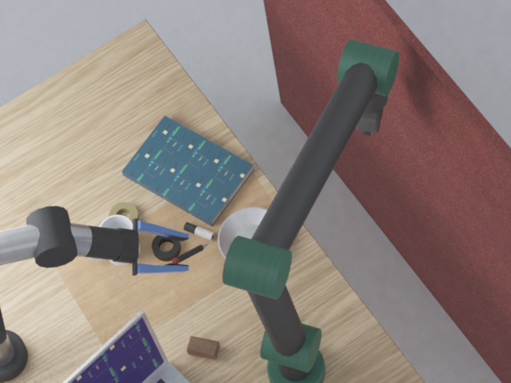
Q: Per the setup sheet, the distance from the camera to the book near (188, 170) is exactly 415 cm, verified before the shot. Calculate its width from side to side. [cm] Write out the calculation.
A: Distance from the camera ~ 415.0 cm (from the question)
Edges: (169, 202), (206, 138)
Apparent size = sqrt((206 - 169)**2 + (202 - 138)**2) = 74 px
Focal length ~ 2050 px
True size = distance from the camera * apparent size / focal length = 415.0 * 74 / 2050 = 15.0 cm
